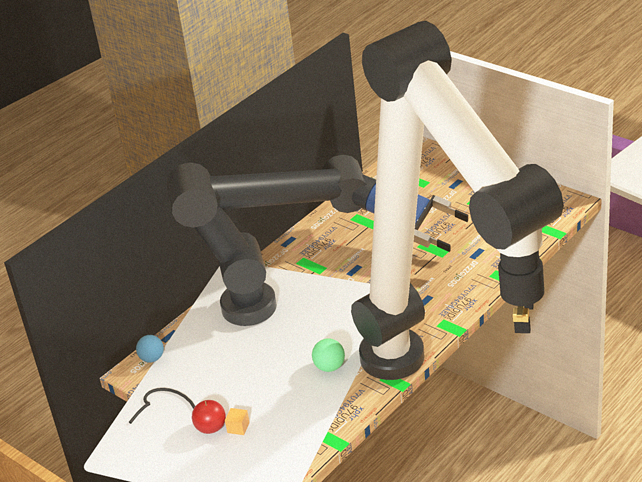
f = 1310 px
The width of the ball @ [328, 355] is 0.07m.
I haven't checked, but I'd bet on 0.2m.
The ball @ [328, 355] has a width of 0.07m.
